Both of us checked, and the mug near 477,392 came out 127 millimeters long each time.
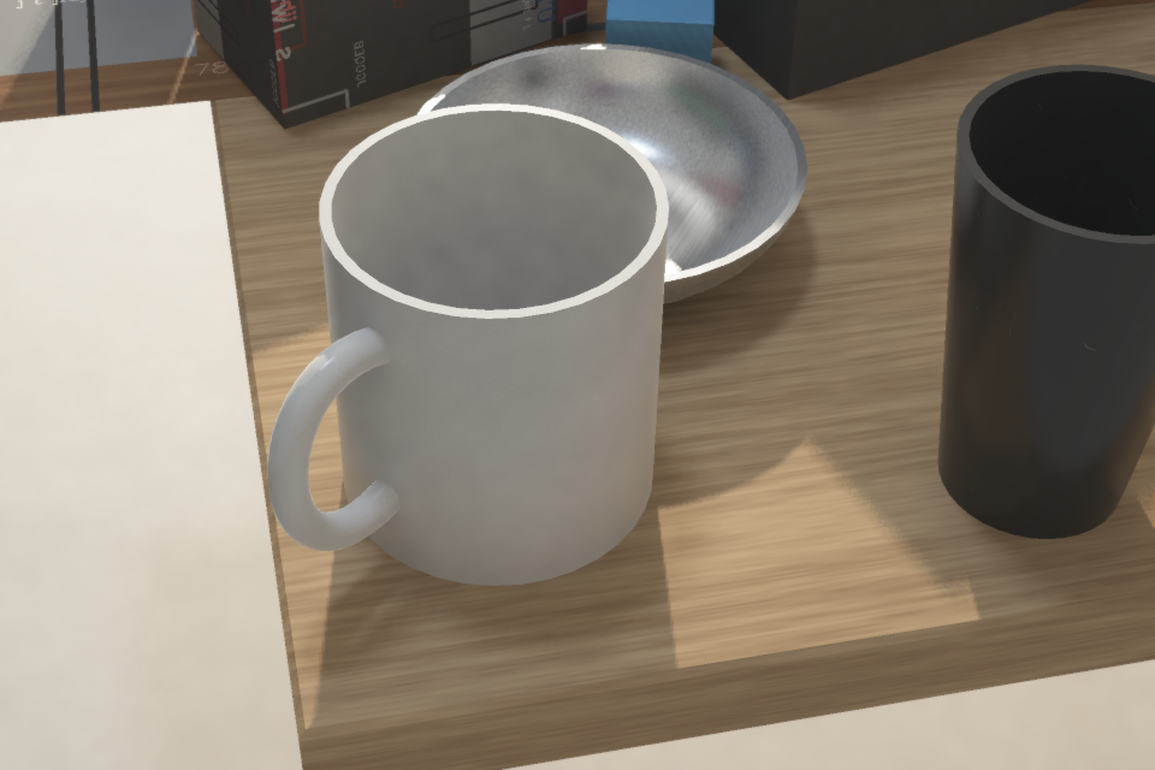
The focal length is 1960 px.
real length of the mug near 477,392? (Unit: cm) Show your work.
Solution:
Real size = 12.7 cm (your figure)
So the length is 12.7 cm.
